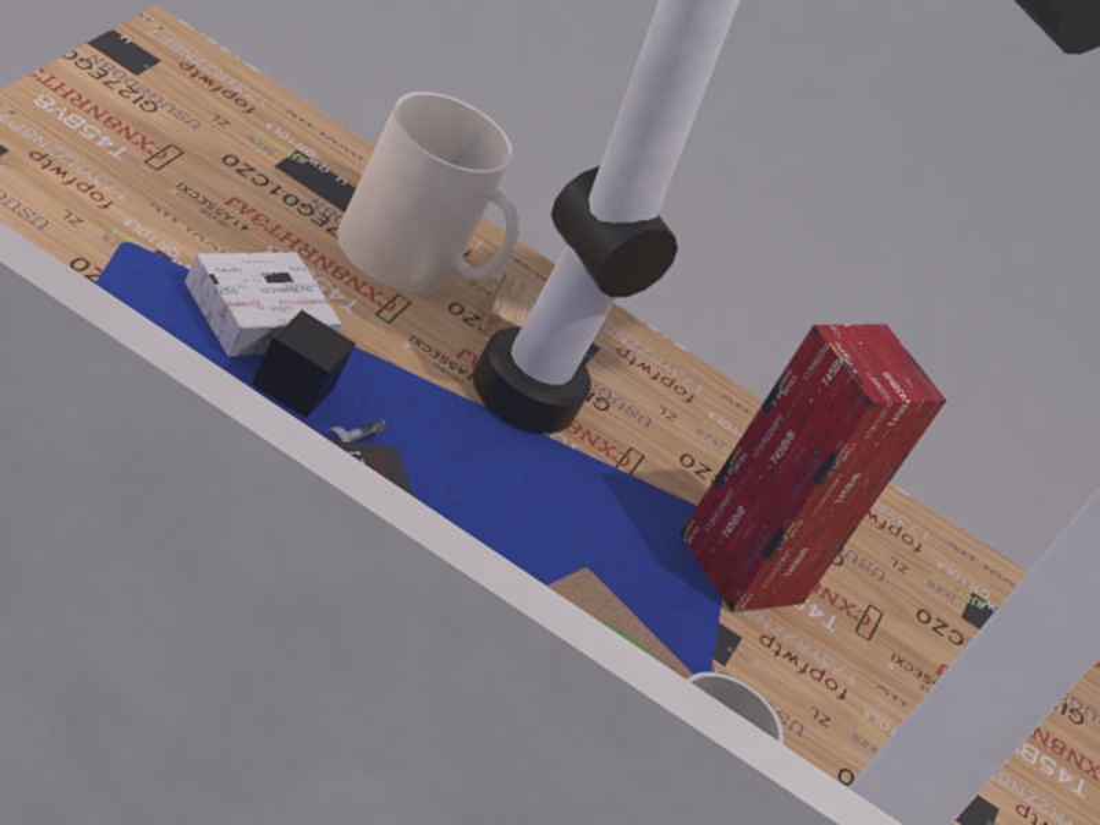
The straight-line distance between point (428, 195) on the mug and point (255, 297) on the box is 0.16m.
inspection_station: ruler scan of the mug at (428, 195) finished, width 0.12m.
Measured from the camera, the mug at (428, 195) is 1.61m away.
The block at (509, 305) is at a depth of 1.67m.
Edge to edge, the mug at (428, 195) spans 0.12m.
